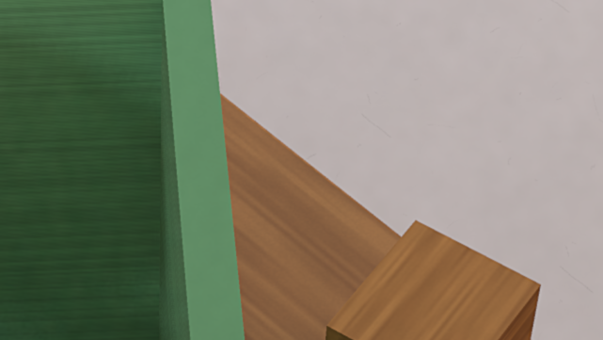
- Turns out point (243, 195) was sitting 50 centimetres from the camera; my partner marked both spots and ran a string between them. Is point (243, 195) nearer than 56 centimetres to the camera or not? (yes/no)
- Yes
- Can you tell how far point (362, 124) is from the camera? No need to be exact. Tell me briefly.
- 137 centimetres.
